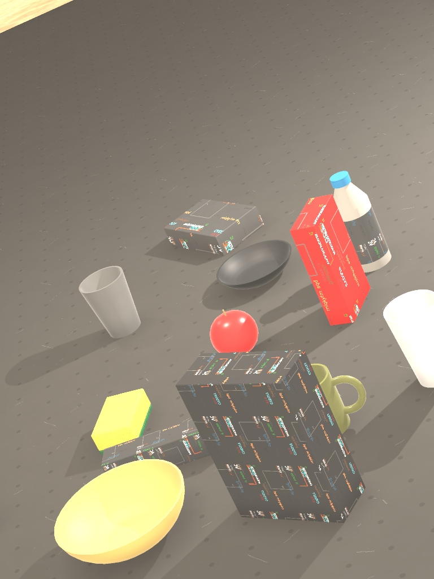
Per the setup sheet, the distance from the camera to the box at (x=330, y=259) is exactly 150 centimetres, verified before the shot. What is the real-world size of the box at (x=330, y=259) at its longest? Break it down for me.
Depth ~ 150.0 cm (from the question)
Opposite edges: (307, 202), (355, 319)
Span in the image = sqrt((355 - 307)**2 + (319 - 202)**2) = 126 px
Focal length ~ 1390 px
Physical span = depth * span in the image / focal length = 150.0 * 126 / 1390 = 13.6 cm
